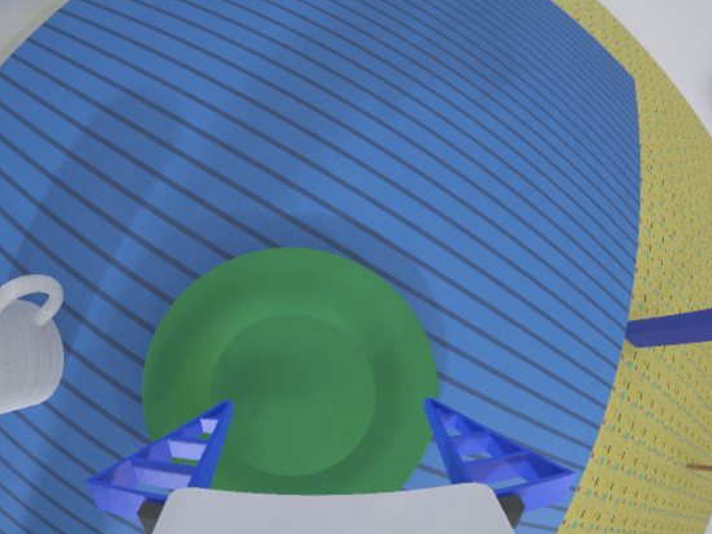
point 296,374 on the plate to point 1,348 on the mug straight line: 18.9 cm.
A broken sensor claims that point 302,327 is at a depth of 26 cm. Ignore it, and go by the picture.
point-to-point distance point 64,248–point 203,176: 12.3 cm.
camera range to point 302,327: 25.4 cm.
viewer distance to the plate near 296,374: 24.6 cm.
